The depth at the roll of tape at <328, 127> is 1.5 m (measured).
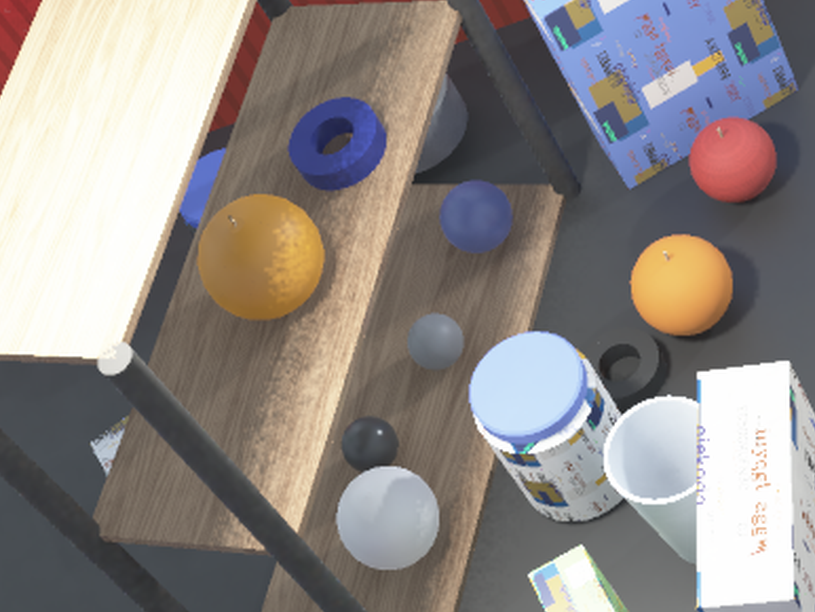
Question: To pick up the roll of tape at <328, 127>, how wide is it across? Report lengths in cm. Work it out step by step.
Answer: Depth = 150.0 cm (your figure)
Edges: (298, 170), (377, 117)
Apparent span = √((377 - 298)² + (170 - 117)²) = 95 px
Focal length ≈ 2240 px
True span = depth × apparent span / focal length = 150.0 × 95 / 2240 = 6.4 cm
